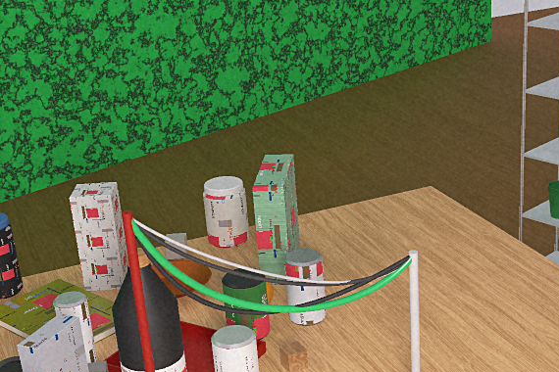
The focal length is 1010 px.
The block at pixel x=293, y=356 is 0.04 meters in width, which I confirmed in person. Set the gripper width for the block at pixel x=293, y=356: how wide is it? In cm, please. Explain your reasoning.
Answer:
Actual span = 4.0 cm (given)
So the width is 4.0 cm.
